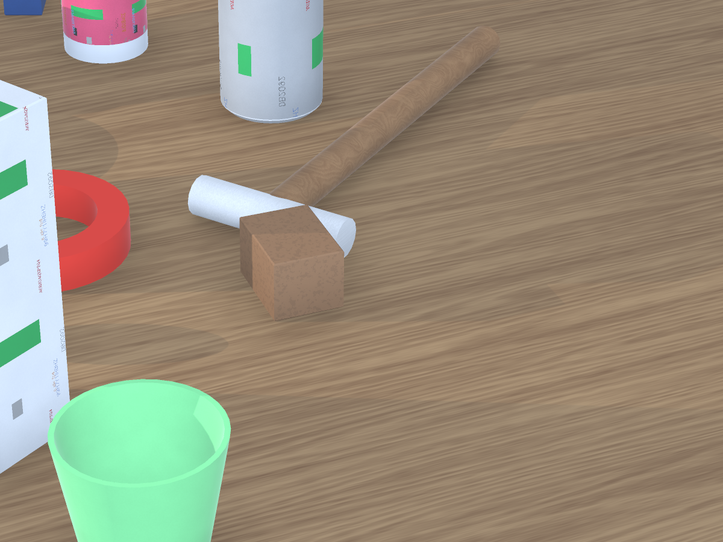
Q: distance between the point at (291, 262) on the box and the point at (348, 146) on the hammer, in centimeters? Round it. 18 centimetres.
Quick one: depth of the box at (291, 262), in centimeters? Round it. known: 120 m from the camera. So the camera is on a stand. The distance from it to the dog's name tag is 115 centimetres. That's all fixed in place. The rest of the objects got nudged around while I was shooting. 120 m can't be right. It looks like about 116 centimetres.
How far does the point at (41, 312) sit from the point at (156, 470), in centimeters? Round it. 11 centimetres.
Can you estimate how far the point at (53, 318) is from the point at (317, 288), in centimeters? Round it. 19 centimetres.
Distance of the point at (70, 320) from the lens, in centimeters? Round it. 118 centimetres.
